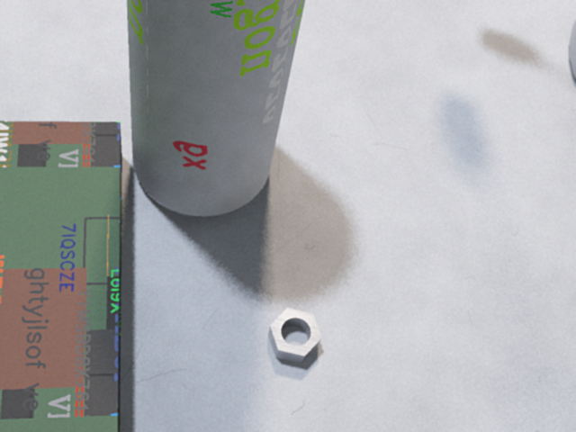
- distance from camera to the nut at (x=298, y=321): 13.5 in
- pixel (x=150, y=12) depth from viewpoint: 10.5 in
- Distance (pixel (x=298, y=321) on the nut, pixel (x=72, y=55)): 5.7 in
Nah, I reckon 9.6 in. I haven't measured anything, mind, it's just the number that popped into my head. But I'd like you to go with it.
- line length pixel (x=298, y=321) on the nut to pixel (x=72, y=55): 5.7 in
